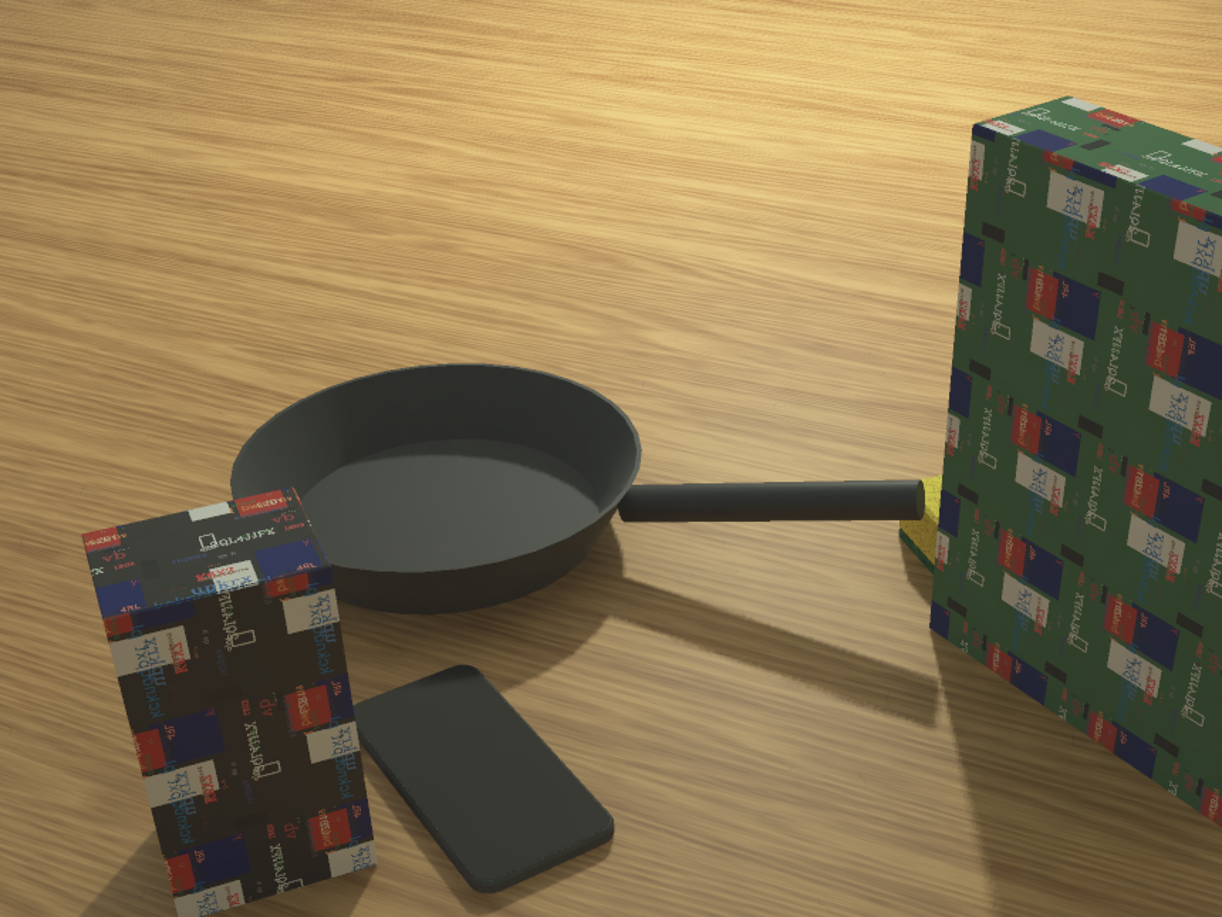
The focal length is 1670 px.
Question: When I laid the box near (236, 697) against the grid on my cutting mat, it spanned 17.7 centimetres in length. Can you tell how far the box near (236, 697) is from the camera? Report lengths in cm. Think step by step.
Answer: Physical size = 17.7 cm (given)
Endpoints: (195, 509), (291, 888)
Size in pixels = sqrt((291 - 195)^2 + (888 - 509)^2) = 391 px
Depth = focal length * physical size / size in pixels = 1670 * 17.7 / 391 = 75.6 cm
